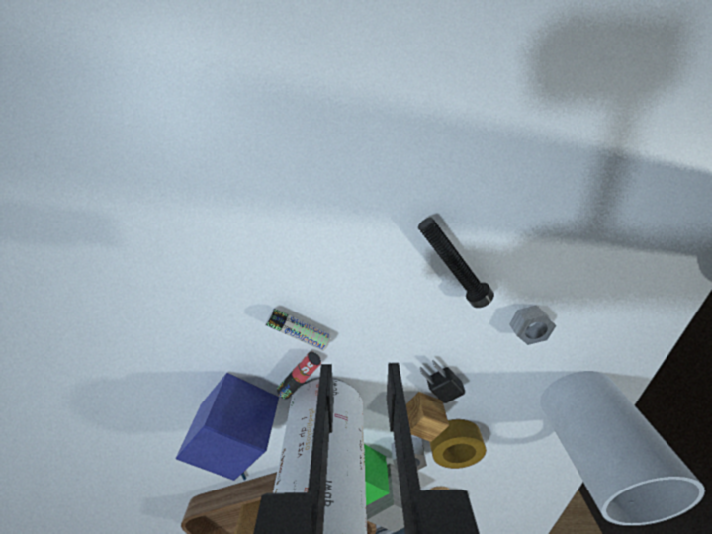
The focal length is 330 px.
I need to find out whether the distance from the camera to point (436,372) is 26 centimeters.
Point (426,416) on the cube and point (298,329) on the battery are 13 centimeters apart.
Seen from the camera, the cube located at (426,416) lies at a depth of 28 centimeters.
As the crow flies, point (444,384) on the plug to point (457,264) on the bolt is 11 centimeters.
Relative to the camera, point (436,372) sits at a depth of 29 centimeters.
